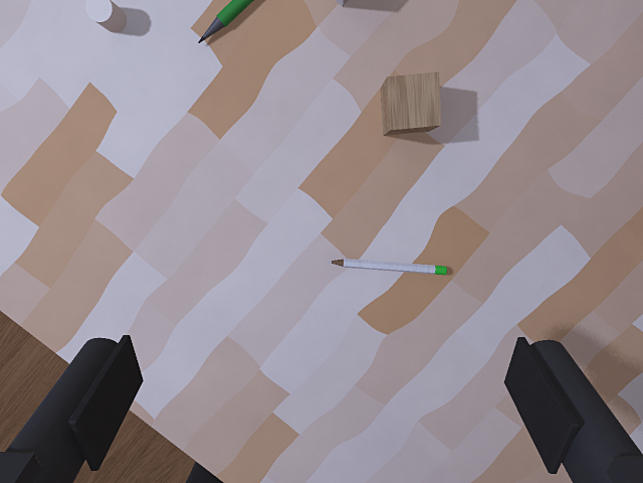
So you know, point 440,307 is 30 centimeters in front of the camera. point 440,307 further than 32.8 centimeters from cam Nope
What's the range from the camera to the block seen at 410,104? Approx. 24.8 centimeters
